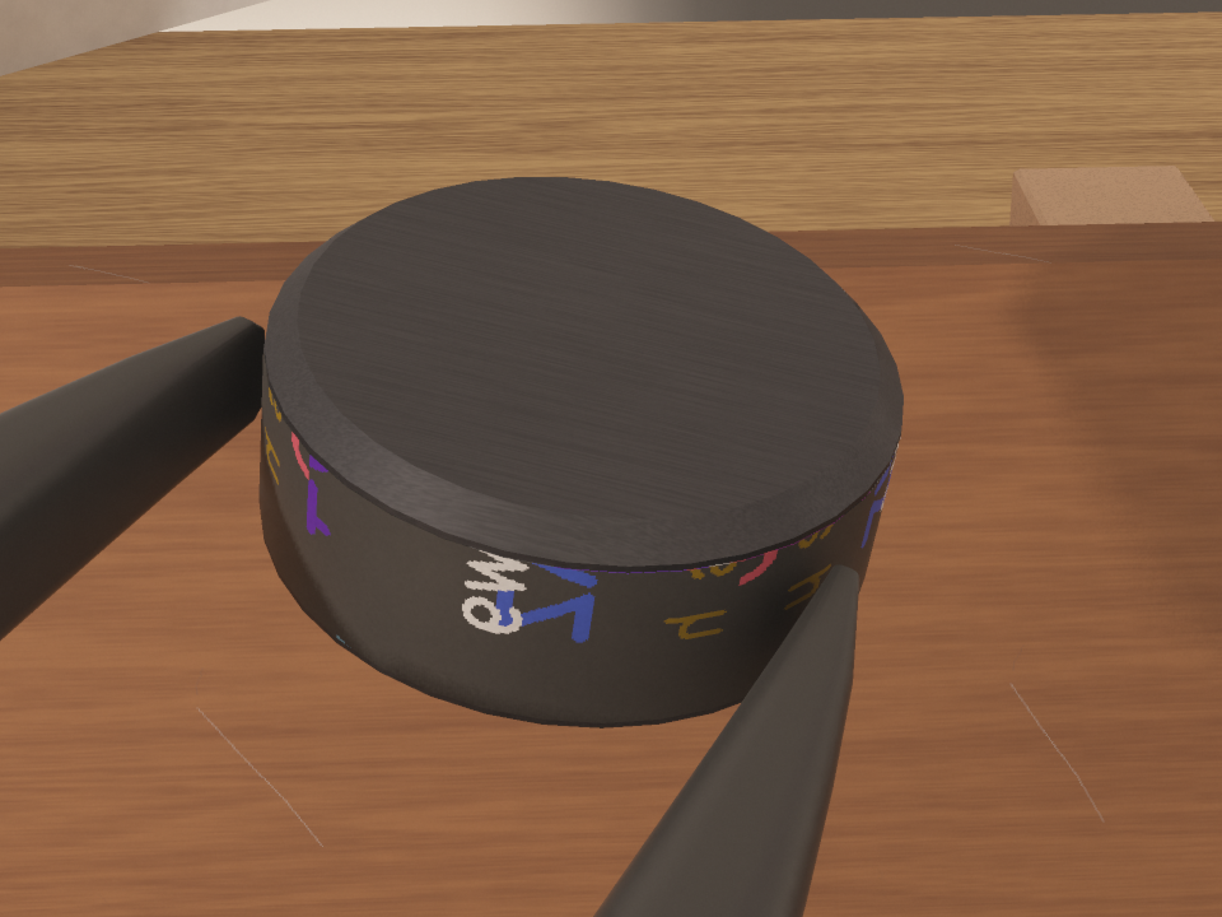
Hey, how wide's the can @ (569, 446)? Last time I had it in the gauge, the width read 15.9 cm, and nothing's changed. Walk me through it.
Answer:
Actual size = 15.9 cm (given)
So the width is 15.9 cm.
